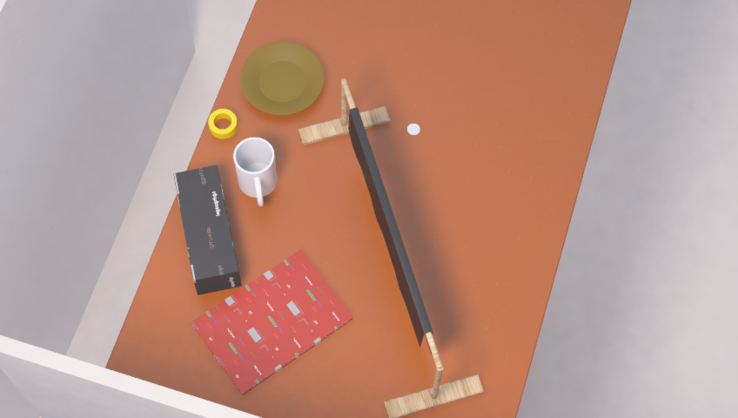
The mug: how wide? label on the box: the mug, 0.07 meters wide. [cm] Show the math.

True span ≈ 7.0 cm (as stated)
There's nothing to calculate: the width is 7.0 cm.
